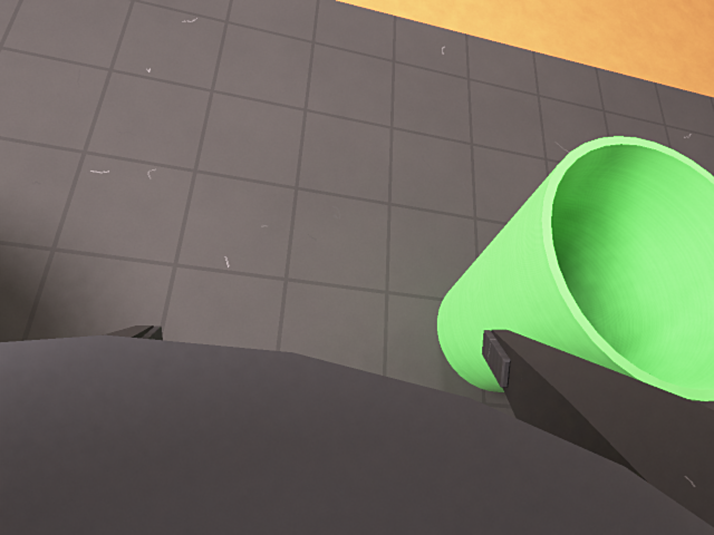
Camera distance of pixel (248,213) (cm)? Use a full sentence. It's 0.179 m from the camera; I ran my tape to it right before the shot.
Pixel (248,213) is at a depth of 17.9 cm.
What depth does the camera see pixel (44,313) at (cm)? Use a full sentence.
Relative to the camera, pixel (44,313) sits at a depth of 15 cm.
